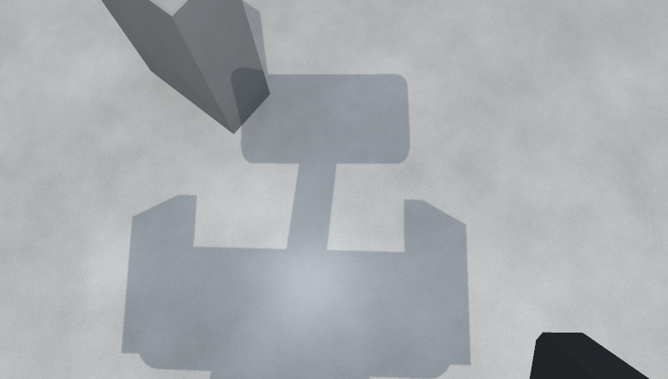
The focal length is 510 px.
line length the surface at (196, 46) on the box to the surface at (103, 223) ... 11.1cm
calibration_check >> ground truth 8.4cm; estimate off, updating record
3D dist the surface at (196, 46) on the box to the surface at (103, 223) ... 8.4cm
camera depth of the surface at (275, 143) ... 19.7cm
